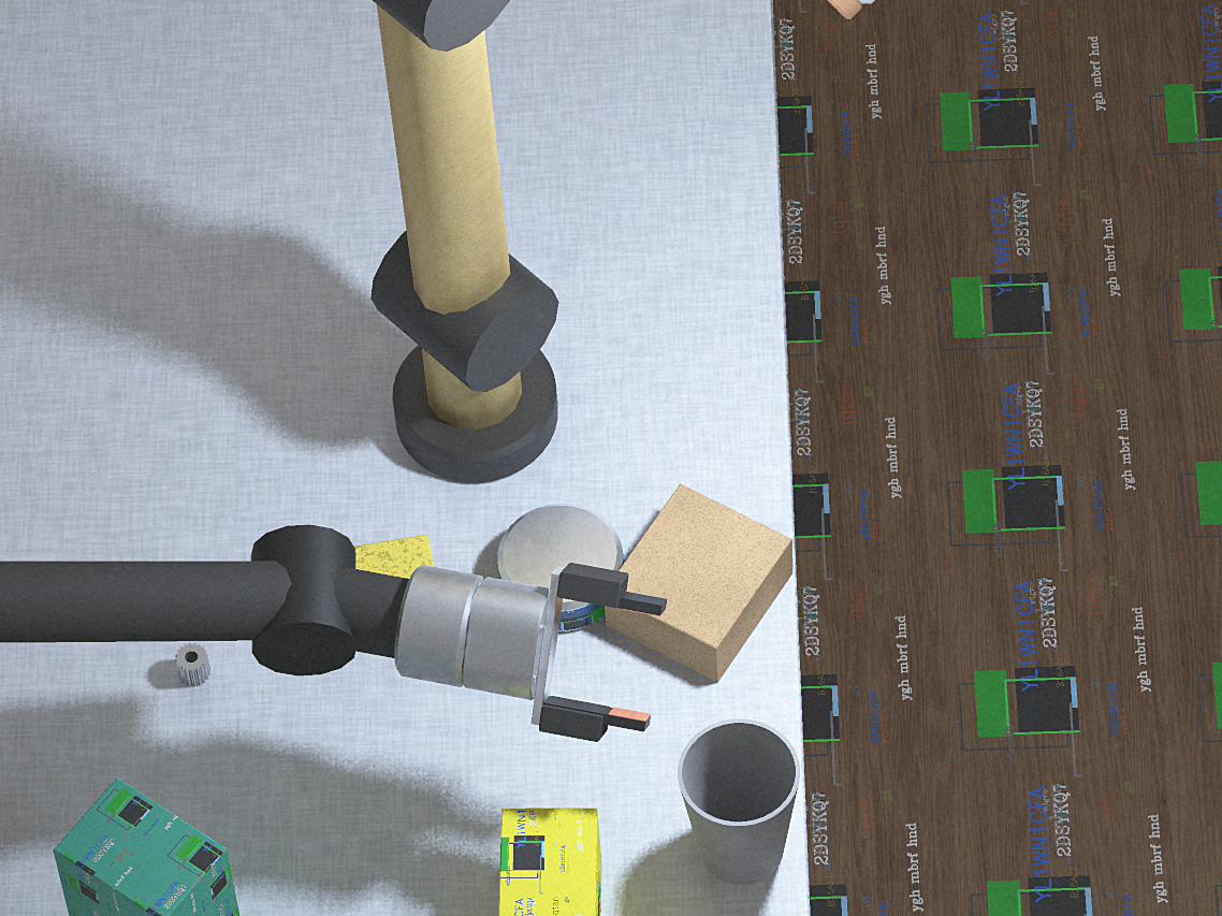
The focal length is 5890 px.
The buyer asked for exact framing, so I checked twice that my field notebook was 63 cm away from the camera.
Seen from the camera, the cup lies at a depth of 389 cm.
